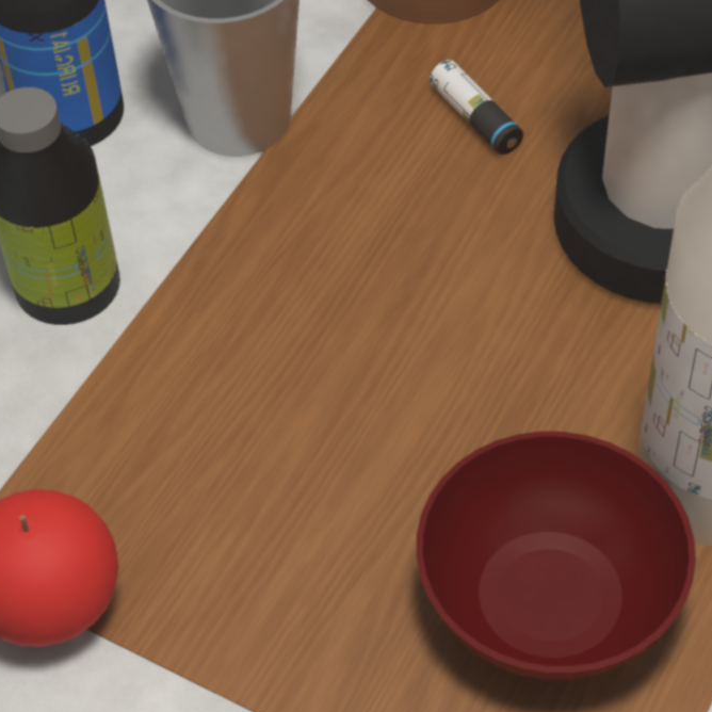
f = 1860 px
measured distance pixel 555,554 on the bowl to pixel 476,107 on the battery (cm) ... 27.9
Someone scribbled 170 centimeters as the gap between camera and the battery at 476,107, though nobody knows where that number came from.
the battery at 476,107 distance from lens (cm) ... 102.6
